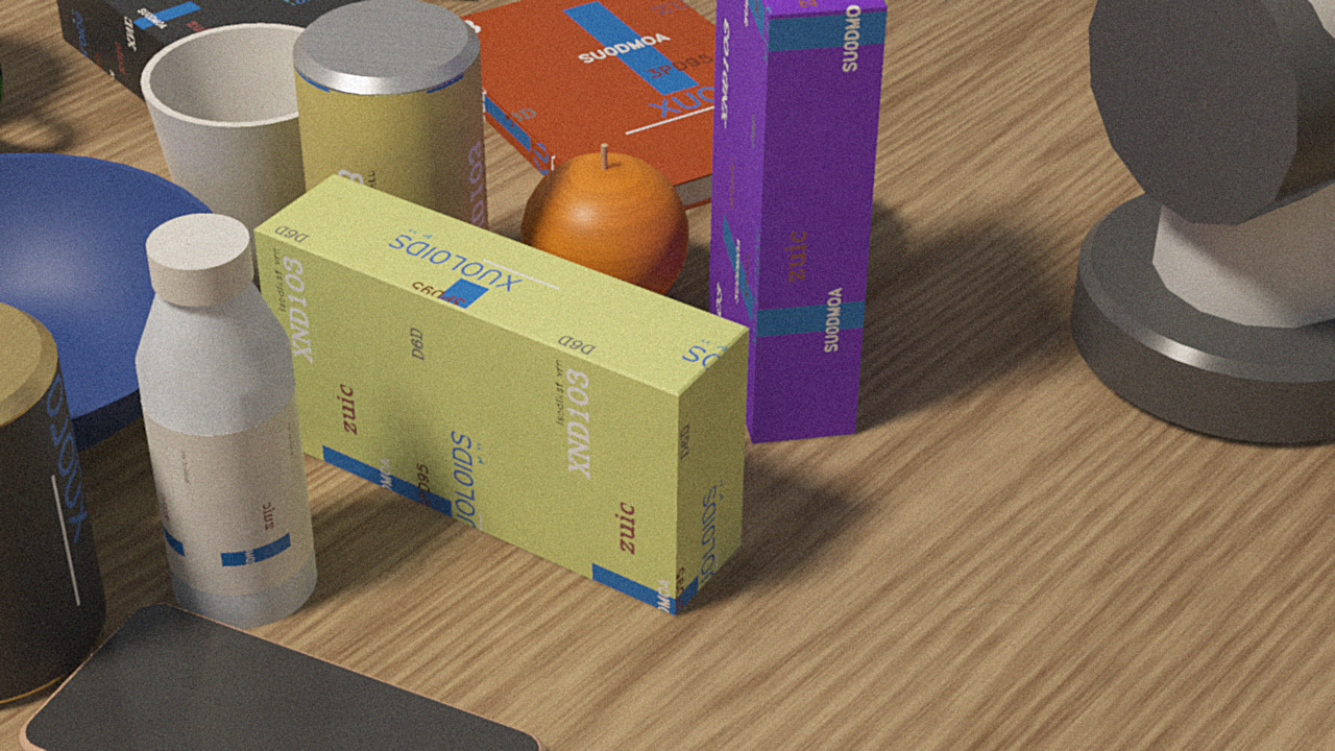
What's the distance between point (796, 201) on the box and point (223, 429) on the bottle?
8 inches

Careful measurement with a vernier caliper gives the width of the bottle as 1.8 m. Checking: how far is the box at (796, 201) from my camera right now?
29.2 inches

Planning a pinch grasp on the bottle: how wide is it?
It looks closer to 1.8 inches, so I'd double-check that 1.8 m.

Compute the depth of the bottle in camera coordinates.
26.5 inches

